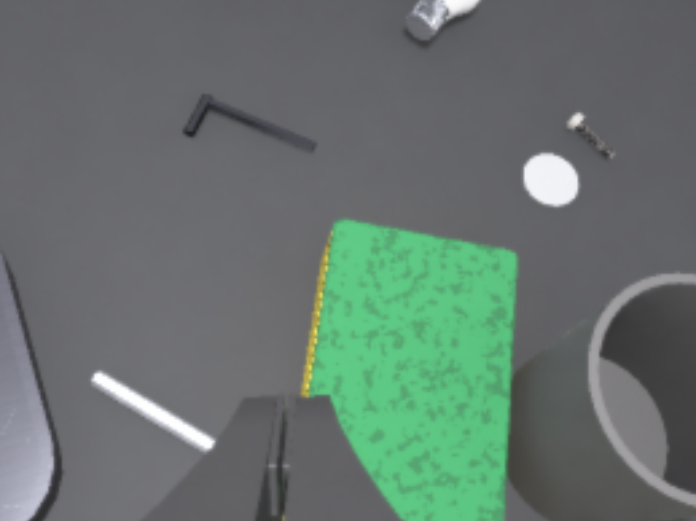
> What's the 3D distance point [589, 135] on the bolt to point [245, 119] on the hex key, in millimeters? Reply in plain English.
It comes to 144 millimetres.
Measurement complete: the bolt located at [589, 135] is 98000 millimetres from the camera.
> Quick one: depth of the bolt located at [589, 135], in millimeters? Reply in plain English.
About 349 millimetres, going by the photo. Is 98000 millimetres a typo?
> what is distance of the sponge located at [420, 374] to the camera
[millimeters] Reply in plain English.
265 millimetres or so.
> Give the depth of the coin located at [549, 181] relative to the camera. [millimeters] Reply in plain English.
Roughly 340 millimetres from the viewpoint.
